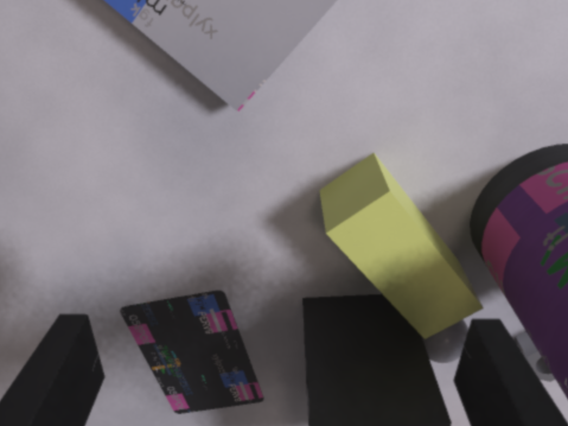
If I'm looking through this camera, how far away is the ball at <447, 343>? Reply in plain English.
It's roughly 8 inches from the lens.
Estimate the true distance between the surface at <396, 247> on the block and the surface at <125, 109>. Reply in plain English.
Looks like 5 inches.
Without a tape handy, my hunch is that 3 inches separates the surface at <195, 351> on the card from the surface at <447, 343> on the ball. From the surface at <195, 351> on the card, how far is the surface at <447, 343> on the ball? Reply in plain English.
~5 inches
